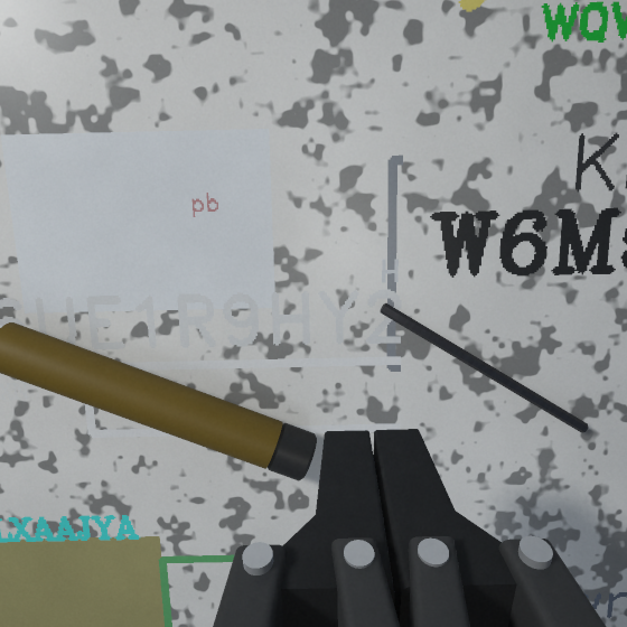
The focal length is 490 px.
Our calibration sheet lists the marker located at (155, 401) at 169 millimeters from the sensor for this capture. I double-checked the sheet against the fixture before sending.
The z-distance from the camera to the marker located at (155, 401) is 169 millimeters.
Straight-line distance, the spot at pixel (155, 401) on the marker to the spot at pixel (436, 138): 134 millimeters.
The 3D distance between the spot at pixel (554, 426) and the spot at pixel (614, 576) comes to 73 millimeters.
